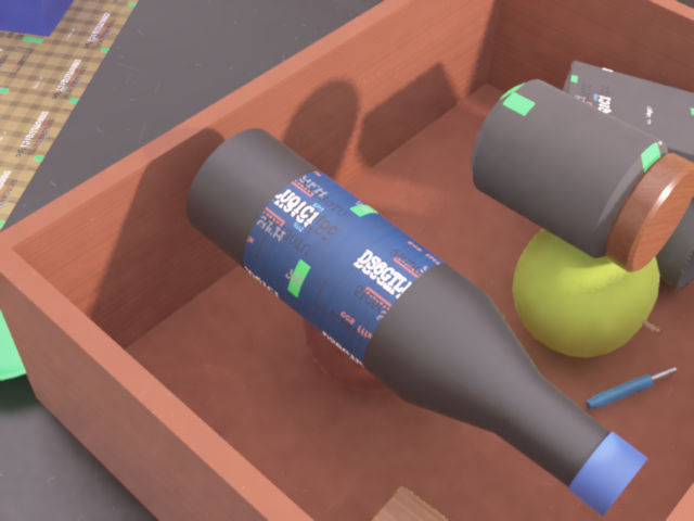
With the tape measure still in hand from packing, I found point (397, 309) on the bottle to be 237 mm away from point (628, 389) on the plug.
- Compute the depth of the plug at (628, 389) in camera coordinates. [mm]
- 653 mm
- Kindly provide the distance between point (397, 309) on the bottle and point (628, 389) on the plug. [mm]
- 237 mm
